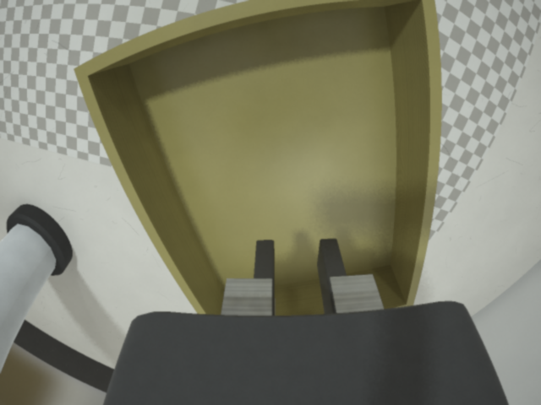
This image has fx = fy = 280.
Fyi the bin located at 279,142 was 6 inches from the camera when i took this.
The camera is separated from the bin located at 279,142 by 6 inches.
